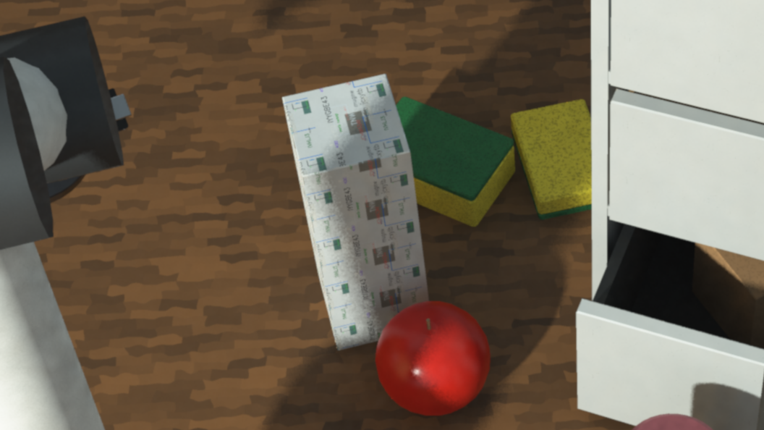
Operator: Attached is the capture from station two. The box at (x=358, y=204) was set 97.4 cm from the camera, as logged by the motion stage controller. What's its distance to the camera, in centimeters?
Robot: 97.4
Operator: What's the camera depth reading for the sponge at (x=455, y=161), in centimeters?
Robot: 111.9
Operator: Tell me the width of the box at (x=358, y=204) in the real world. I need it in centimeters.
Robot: 6
